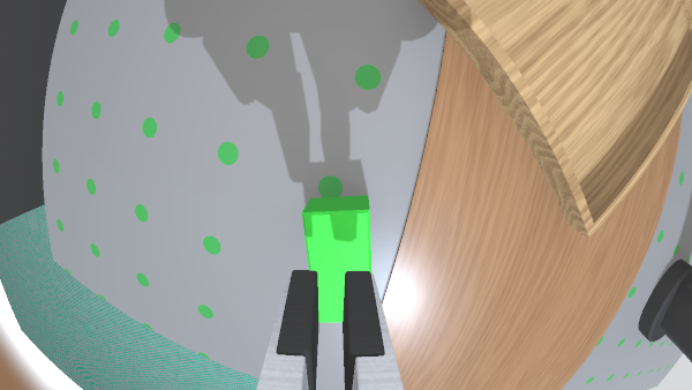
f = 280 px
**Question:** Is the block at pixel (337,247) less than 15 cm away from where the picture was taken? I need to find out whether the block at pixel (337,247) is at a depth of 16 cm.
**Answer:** Yep

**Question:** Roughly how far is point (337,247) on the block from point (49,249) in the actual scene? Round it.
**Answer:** Going straight from point (337,247) on the block to point (49,249) covers 274 cm.

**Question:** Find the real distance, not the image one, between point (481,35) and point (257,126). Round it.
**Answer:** Measured in 3D, the distance from point (481,35) to point (257,126) is 11 cm.

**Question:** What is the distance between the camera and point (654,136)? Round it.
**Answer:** Point (654,136) has a depth from the camera of 9 cm.

